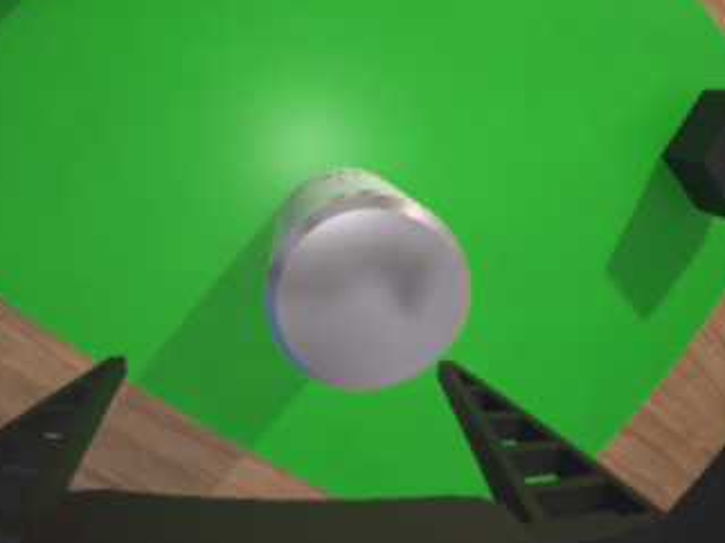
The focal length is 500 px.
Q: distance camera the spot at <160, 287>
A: Around 27.3 cm
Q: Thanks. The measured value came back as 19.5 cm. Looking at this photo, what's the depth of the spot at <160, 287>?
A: 19.5 cm
